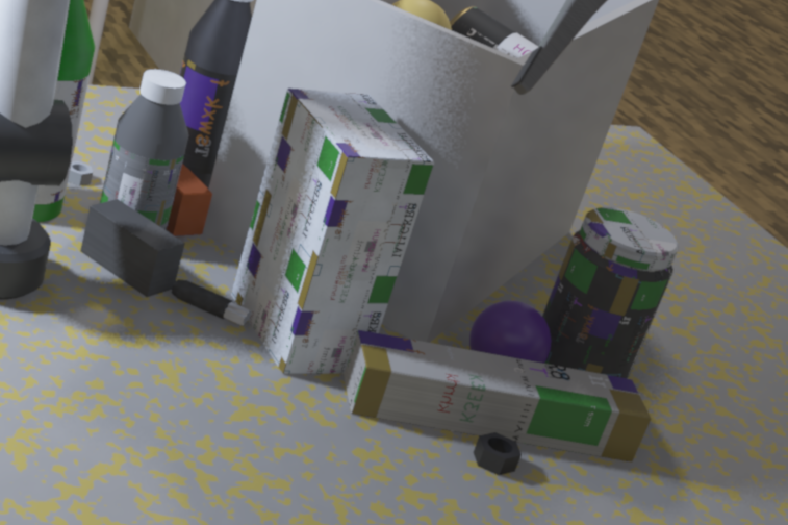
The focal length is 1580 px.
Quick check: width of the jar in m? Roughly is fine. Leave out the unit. 0.07
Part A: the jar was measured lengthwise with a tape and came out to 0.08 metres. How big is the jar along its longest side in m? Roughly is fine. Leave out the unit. 0.08
